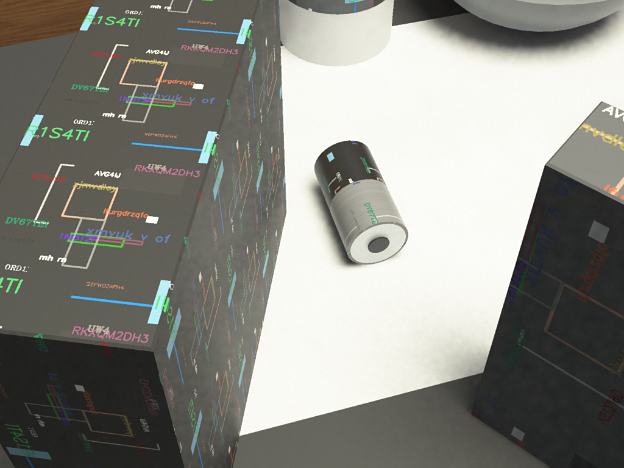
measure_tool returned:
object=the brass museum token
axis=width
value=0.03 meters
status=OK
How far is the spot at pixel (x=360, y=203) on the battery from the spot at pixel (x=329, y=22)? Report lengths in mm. 150 millimeters
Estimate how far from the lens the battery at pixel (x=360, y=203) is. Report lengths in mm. 427 millimeters
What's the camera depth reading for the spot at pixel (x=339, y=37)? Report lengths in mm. 530 millimeters
